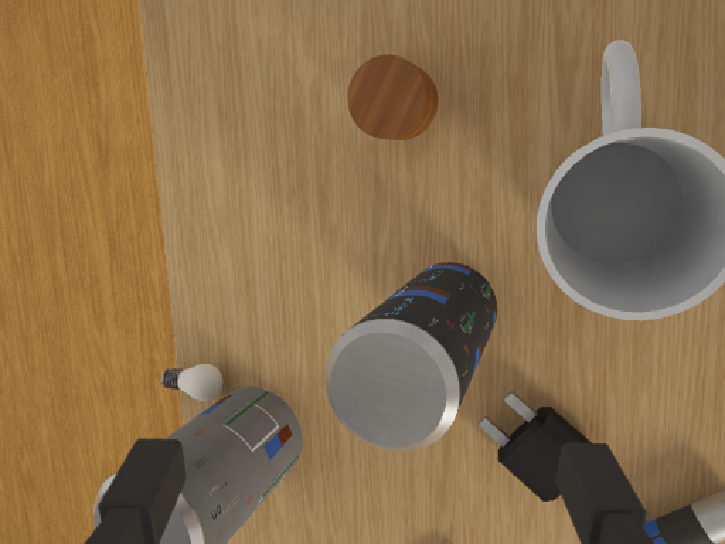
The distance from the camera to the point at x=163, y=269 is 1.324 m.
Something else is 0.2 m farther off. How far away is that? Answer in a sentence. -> That comes to 1.524 m.
